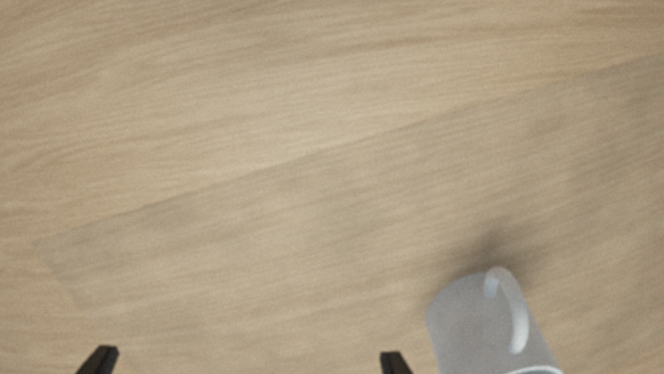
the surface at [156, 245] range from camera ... 28.7 centimetres
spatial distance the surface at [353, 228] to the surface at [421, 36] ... 13 centimetres
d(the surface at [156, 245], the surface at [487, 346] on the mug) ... 23.5 centimetres
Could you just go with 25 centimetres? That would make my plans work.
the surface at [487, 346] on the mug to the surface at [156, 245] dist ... 23.5 centimetres
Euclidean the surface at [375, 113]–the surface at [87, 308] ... 28.1 centimetres
